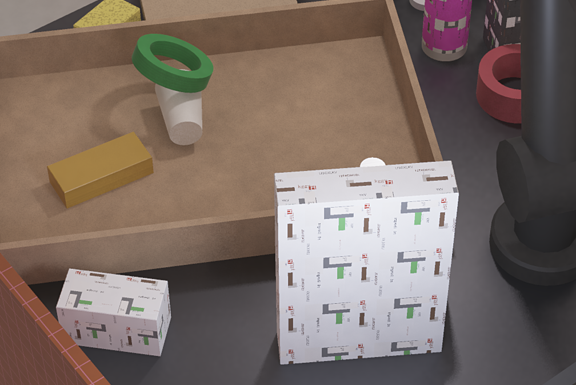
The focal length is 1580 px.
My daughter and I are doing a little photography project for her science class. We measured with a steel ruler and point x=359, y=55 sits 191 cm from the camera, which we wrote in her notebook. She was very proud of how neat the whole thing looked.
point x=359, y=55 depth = 191 cm.
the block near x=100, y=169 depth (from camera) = 175 cm.
